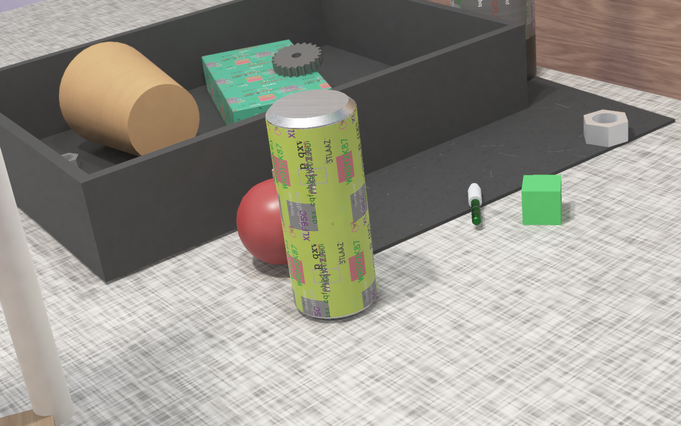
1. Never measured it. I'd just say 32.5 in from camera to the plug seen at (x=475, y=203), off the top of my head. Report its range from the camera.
29 in.
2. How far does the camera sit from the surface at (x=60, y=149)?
36.7 in.
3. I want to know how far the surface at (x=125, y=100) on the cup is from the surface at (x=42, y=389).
12.4 in.
